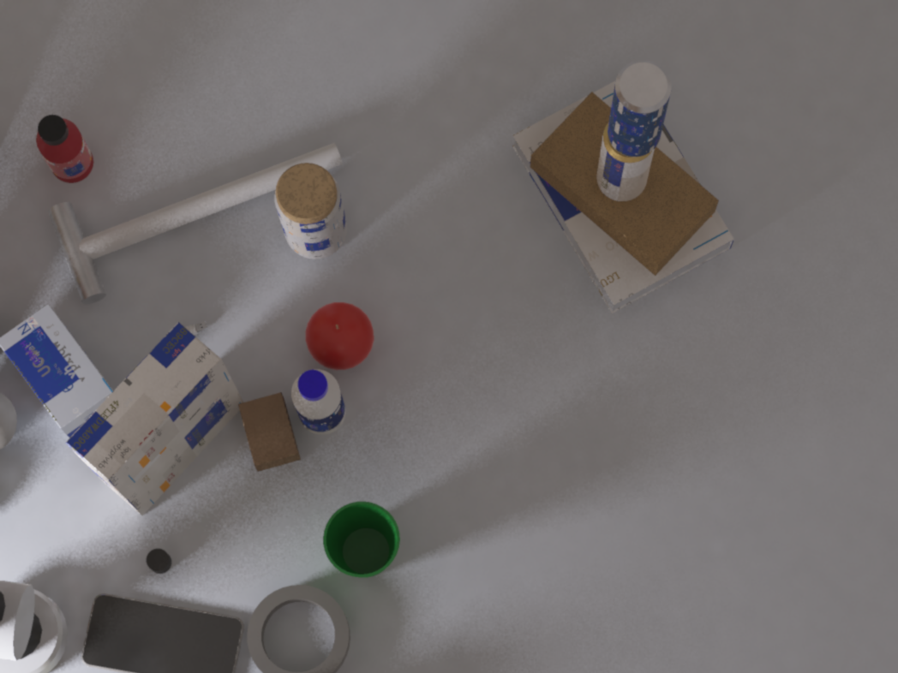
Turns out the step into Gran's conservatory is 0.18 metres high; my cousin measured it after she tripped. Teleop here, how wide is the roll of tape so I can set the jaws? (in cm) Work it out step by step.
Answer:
Depth ≈ 220.4 cm
Opposite edges: (262, 672), (334, 600)
Size in pixels = √((334 - 262)² + (672 - 600)²) = 102 px
Focal length ≈ 2140 px
Real size = depth · size in pixels / focal length = 220.4 · 102 / 2140 = 10.5 cm
